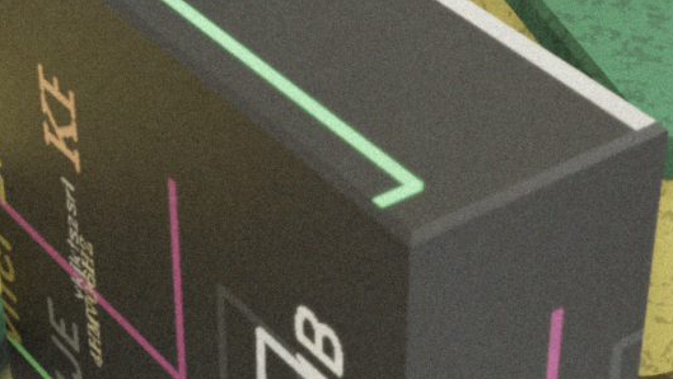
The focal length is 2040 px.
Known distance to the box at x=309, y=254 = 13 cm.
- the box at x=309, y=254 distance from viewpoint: 13 cm
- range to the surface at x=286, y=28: 14 cm
